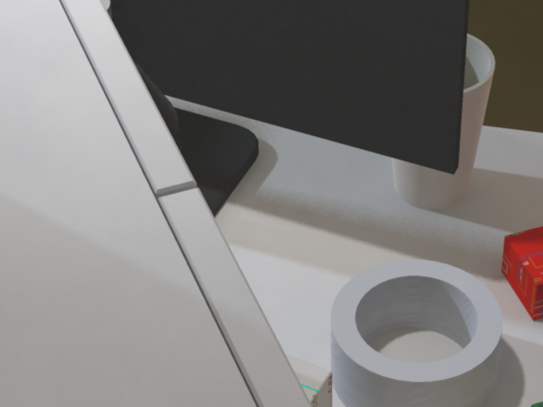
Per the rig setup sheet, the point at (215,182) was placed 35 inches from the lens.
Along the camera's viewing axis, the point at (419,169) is 34 inches out.
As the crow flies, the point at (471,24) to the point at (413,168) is 49 inches.
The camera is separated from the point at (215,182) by 35 inches.
